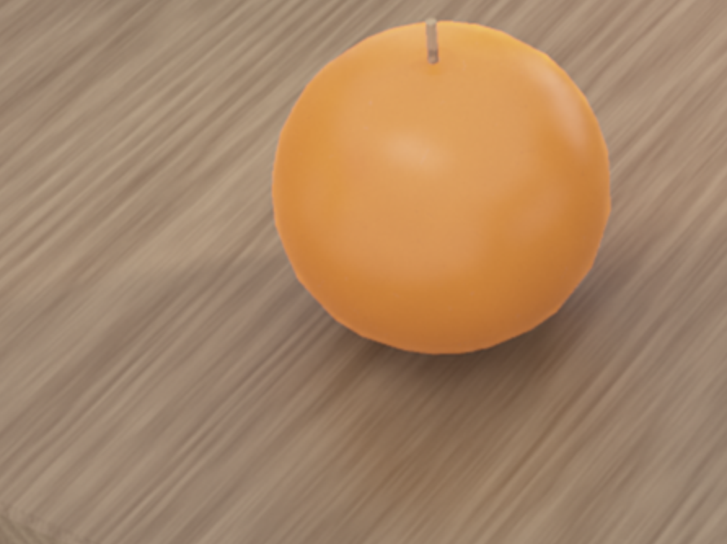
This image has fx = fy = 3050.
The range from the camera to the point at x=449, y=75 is 0.651 m.
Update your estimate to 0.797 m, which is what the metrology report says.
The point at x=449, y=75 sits 0.797 m from the camera.
